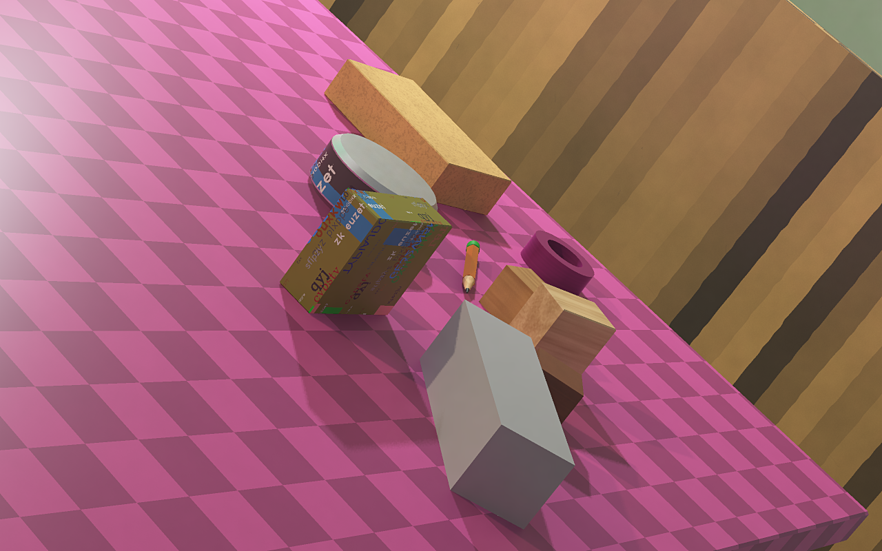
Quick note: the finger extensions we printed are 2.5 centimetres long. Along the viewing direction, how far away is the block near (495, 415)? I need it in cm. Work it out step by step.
Physical size ≈ 6.8 cm
Endpoints: (437, 433), (550, 395)
Apparent size = √((550 - 437)² + (433 - 395)²) = 119 px
Focal length ≈ 2030 px
Depth = focal length · physical size / apparent size = 2030 · 6.8 / 119 = 116.0 cm
